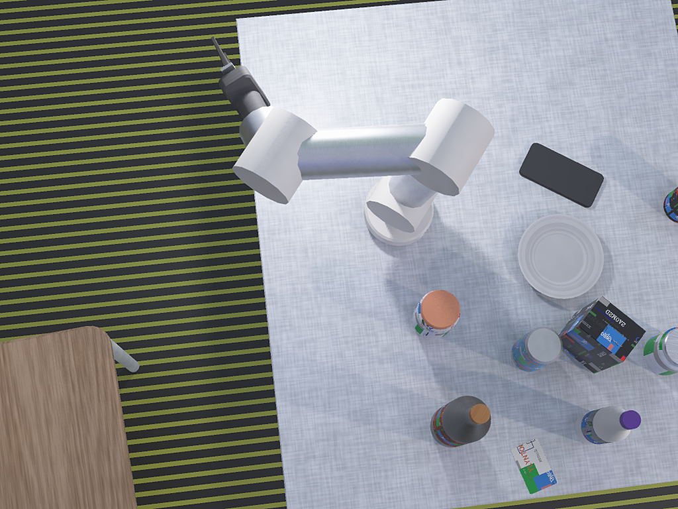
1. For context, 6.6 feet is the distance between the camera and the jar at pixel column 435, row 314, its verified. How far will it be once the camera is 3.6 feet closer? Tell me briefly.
It works out to 3 feet.
